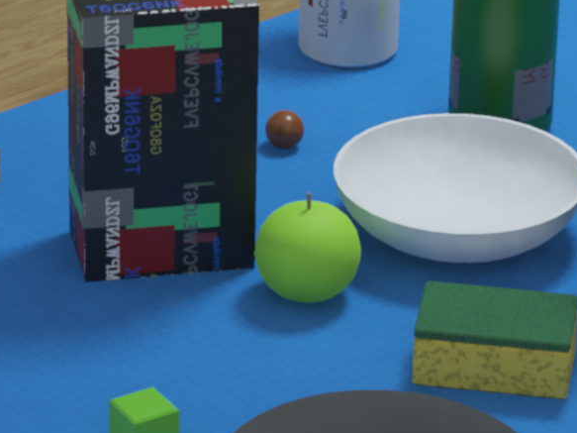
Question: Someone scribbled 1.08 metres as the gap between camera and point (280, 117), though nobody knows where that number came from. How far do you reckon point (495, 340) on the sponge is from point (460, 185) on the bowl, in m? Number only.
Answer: 0.24

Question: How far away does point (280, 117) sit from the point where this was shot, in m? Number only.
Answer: 2.3

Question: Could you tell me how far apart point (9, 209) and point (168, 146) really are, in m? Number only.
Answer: 0.15

